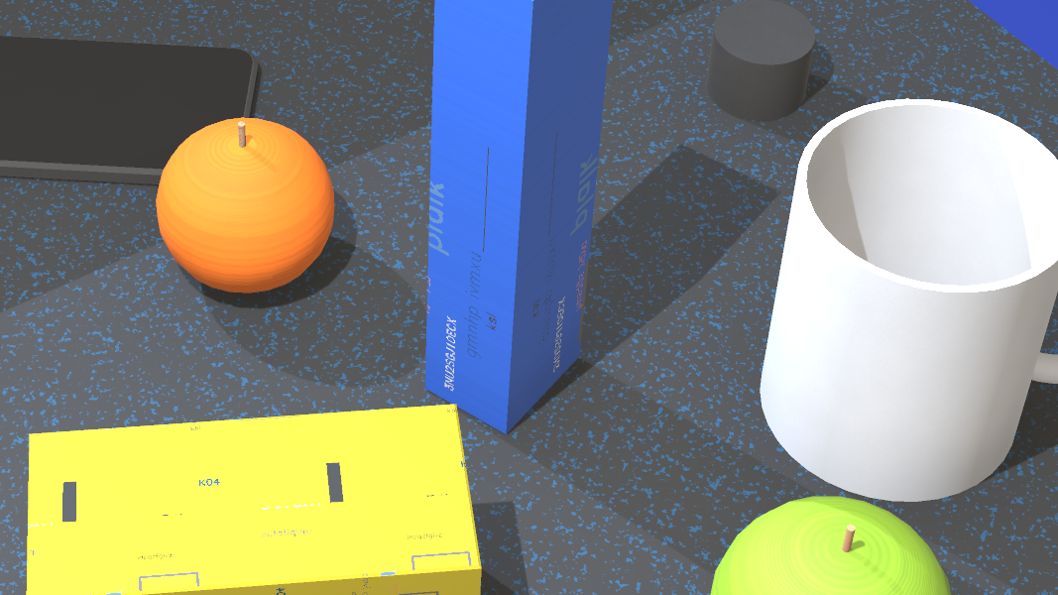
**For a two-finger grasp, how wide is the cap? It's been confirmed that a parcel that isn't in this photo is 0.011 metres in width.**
I'd say 0.039 metres.

